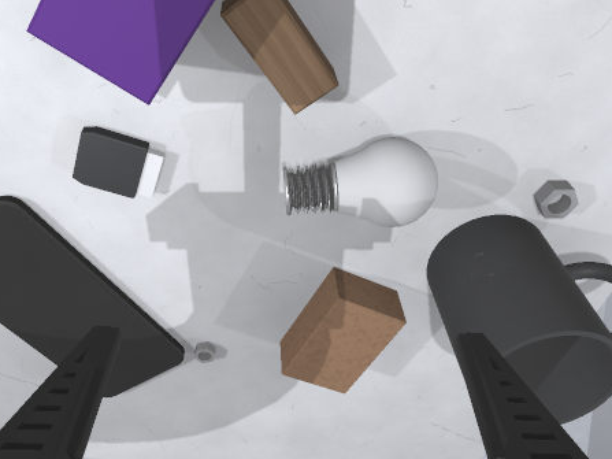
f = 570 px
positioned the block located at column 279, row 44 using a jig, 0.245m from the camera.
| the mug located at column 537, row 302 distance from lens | 0.278m |
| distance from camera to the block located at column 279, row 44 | 0.245m |
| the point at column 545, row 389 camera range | 0.318m |
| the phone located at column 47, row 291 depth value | 0.335m |
